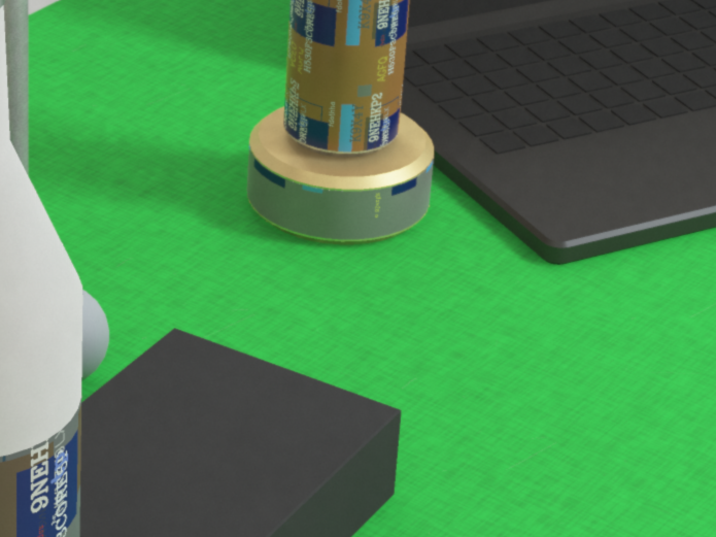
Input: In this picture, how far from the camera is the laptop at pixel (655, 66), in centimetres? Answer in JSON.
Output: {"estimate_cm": 138.2}
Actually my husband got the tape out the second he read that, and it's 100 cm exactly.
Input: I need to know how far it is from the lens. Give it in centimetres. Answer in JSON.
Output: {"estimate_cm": 100}
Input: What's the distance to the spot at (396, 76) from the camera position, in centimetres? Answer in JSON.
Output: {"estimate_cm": 88.2}
